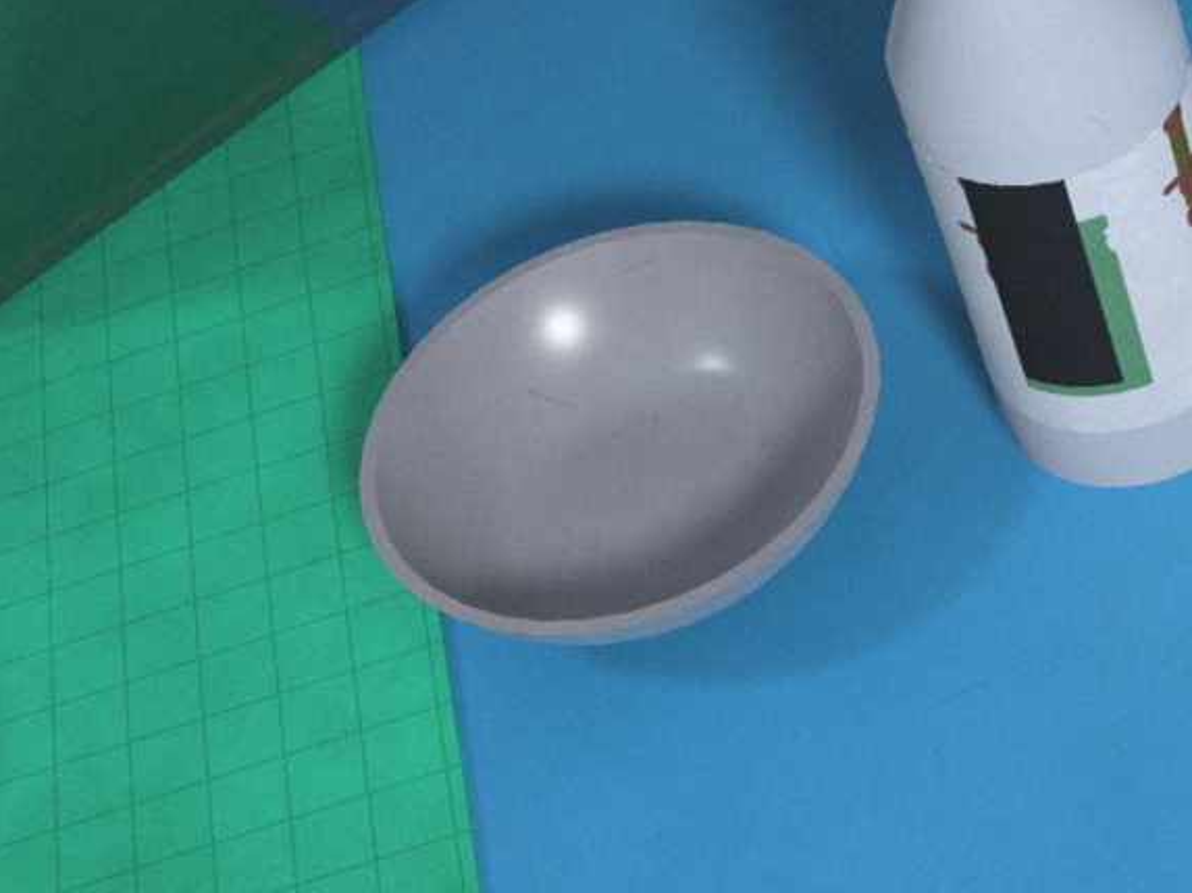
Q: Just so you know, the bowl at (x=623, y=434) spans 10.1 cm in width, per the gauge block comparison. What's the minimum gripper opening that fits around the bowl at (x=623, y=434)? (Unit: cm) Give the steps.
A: Physical size = 10.1 cm, as given
Answer: 10.1 cm
